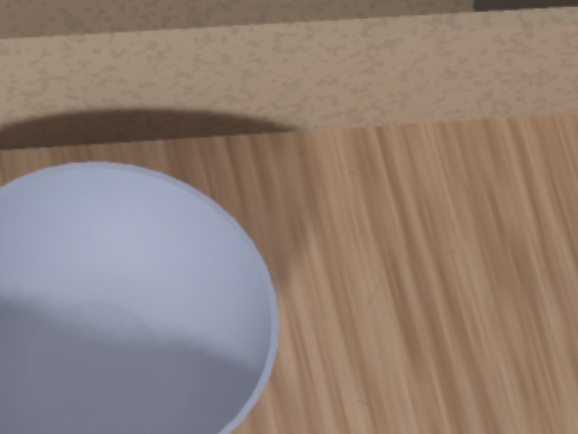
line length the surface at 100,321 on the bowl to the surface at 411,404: 0.135 m
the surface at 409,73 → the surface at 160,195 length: 0.124 m
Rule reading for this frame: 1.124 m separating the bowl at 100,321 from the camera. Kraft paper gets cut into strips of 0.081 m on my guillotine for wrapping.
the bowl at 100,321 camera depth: 1.124 m
